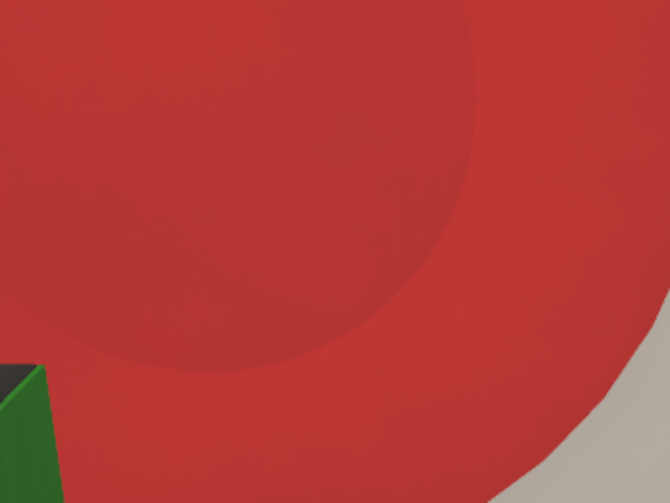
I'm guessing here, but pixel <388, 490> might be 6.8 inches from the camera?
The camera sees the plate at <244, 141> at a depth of 7.1 inches.
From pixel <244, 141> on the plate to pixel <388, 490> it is 3.2 inches.
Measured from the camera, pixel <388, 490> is 7.2 inches away.
